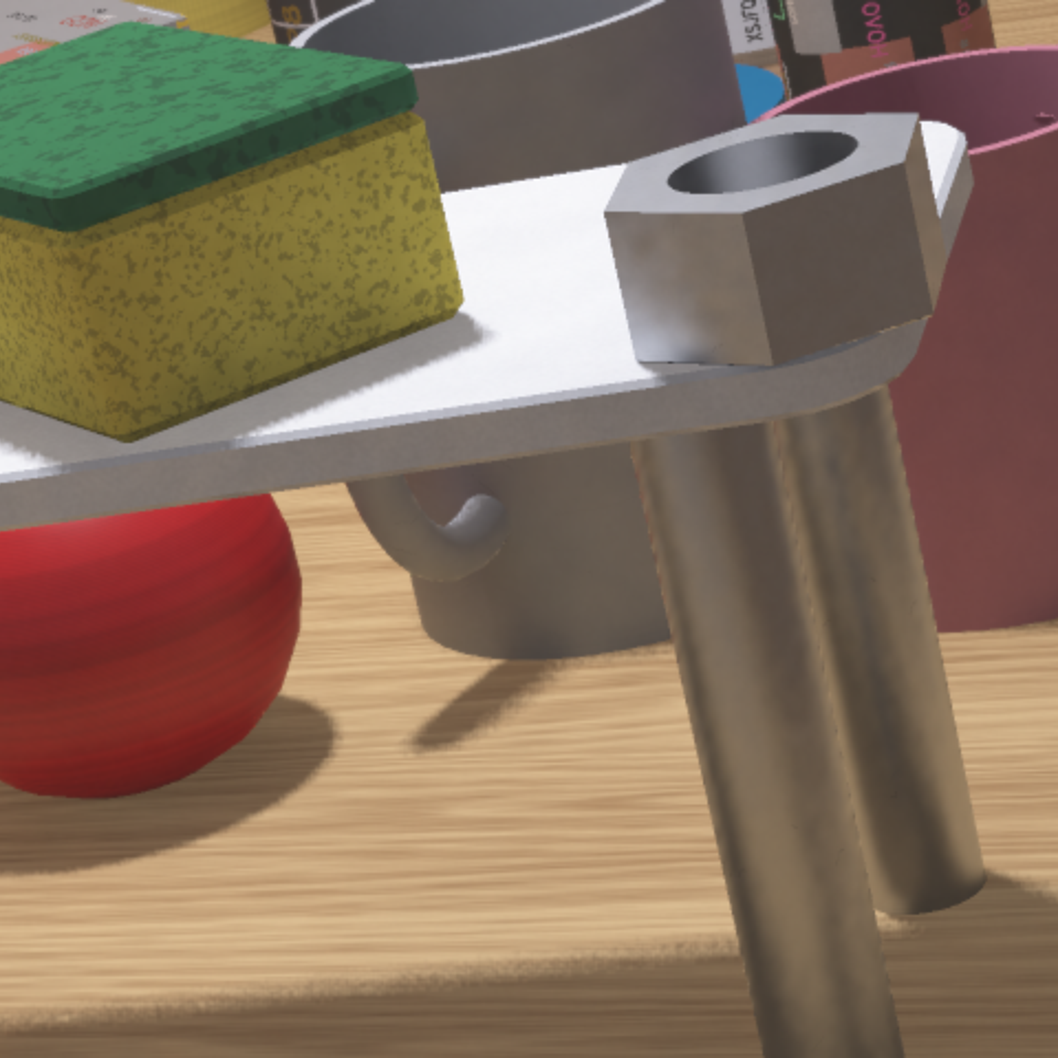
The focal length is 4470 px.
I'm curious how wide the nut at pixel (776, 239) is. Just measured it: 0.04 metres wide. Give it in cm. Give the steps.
Physical size ~ 4.0 cm (your figure)
Answer: 4.0 cm
